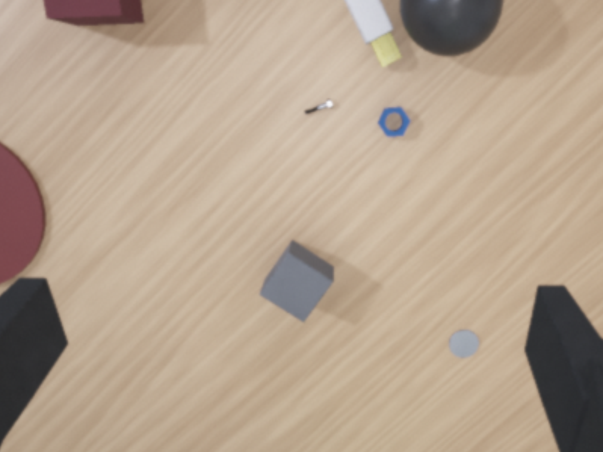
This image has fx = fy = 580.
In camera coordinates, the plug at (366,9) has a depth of 12 inches.
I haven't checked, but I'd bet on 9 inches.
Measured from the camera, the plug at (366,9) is 12 inches away.
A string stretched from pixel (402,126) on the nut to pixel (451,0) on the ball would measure 3 inches.
